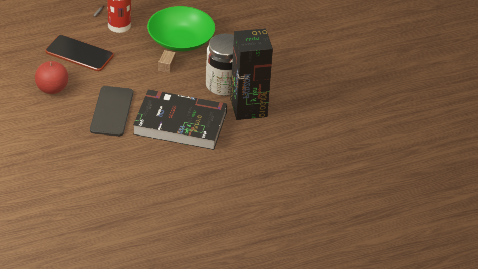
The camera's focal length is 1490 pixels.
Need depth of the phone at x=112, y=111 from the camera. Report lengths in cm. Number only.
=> 327
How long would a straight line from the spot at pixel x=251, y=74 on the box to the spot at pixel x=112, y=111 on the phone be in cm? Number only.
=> 32
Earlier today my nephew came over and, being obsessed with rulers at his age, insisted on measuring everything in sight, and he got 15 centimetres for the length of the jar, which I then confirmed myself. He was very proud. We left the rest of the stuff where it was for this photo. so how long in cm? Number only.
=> 15
